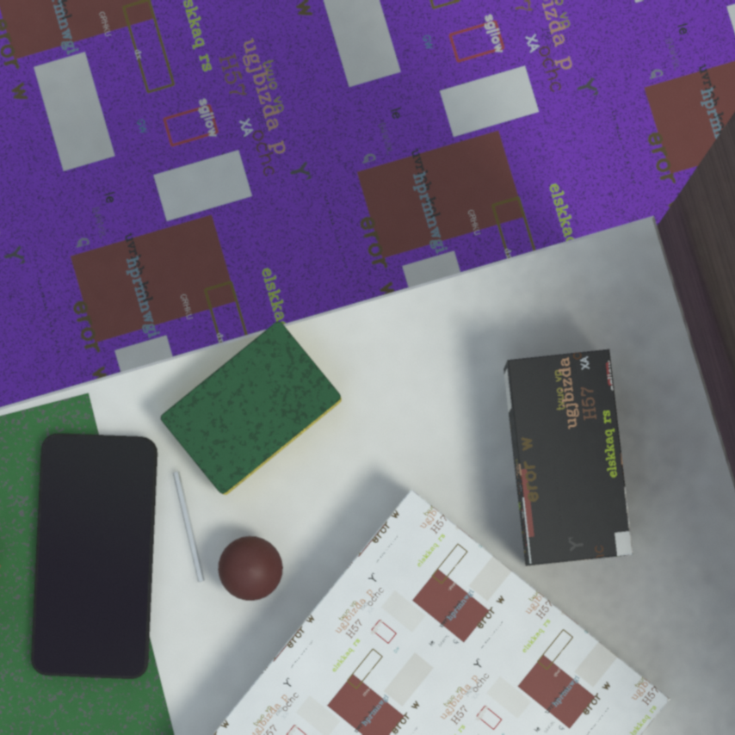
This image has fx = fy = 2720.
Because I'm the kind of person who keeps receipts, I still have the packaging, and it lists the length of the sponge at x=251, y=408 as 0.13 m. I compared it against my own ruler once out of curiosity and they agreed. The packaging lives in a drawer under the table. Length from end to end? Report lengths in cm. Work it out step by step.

True span = 13.0 cm (as stated)
Answer: 13.0 cm
